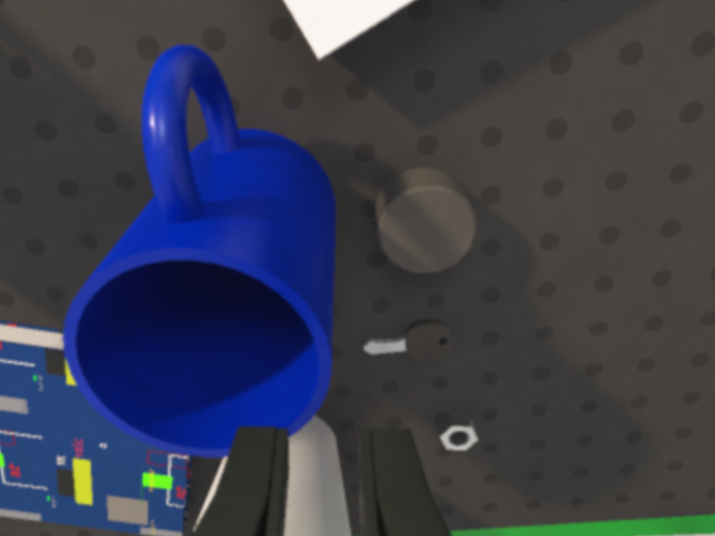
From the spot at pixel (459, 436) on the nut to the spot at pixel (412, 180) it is 0.144 m.
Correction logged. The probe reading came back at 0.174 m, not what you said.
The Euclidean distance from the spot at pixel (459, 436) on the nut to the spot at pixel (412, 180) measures 0.174 m.
